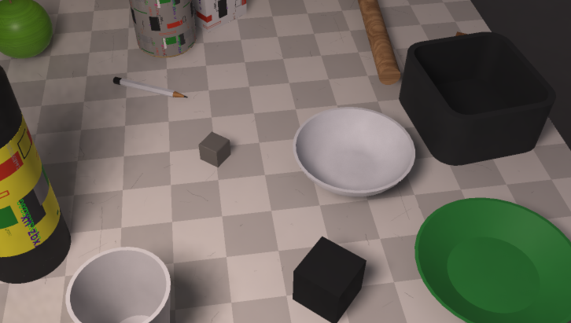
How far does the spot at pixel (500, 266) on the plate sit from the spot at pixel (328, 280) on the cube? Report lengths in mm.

165

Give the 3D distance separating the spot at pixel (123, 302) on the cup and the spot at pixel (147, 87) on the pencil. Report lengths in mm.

293

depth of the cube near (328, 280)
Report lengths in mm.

487

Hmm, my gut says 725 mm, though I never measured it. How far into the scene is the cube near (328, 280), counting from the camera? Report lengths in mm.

487

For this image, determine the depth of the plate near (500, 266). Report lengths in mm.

544

